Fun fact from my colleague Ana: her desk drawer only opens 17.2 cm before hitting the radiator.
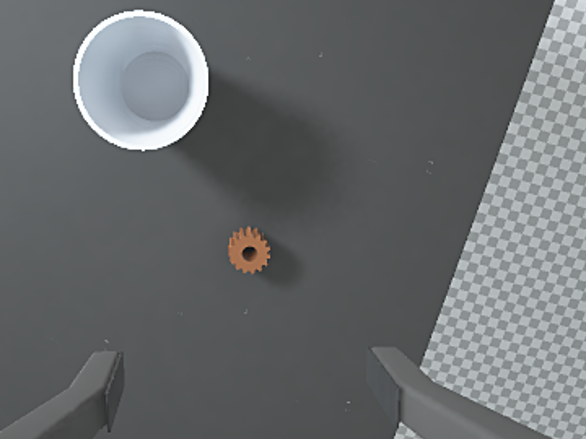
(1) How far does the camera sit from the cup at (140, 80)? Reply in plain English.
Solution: The camera depth at the cup at (140, 80) is 34.6 cm.
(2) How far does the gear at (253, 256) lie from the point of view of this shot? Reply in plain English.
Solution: In camera coordinates, the gear at (253, 256) has a depth of 37.9 cm.
